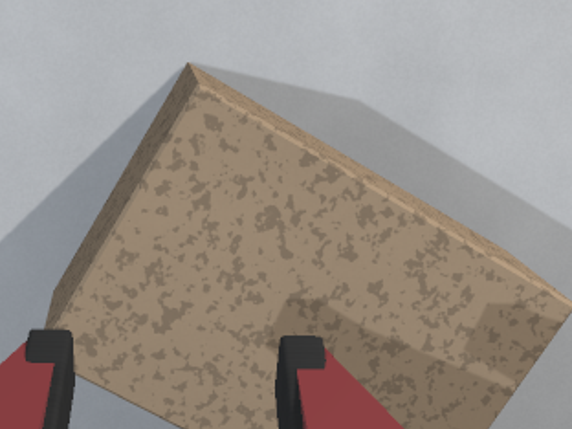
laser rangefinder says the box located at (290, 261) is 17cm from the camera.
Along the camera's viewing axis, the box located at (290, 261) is 17cm out.
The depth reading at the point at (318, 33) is 19.7cm.
